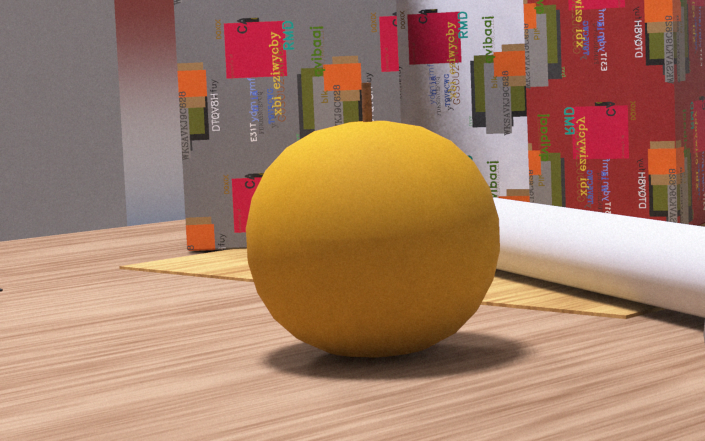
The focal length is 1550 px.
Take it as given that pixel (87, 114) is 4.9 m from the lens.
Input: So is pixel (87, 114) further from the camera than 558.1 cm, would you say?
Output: no
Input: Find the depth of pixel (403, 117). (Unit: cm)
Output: Pixel (403, 117) sits 59.6 cm from the camera.
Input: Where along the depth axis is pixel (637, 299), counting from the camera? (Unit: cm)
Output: The distance from the camera to pixel (637, 299) is 36.1 cm.
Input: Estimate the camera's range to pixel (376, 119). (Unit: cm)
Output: In camera coordinates, pixel (376, 119) has a depth of 51.8 cm.
